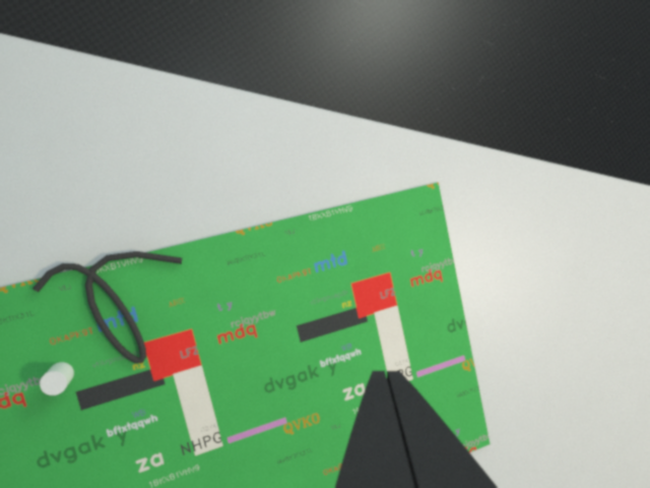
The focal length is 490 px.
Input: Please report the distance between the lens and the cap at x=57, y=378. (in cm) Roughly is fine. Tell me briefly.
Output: It's roughly 38 cm from the lens.
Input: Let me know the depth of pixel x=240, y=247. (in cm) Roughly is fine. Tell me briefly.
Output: Estimated at 43 cm.
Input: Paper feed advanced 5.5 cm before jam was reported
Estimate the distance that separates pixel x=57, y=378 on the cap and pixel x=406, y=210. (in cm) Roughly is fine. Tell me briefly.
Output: About 33 cm, straight-line.
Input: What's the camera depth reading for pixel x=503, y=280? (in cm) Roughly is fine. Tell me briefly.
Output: 51 cm, roughly.
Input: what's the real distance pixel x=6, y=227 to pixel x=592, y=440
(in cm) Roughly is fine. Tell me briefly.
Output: It comes to 62 cm.
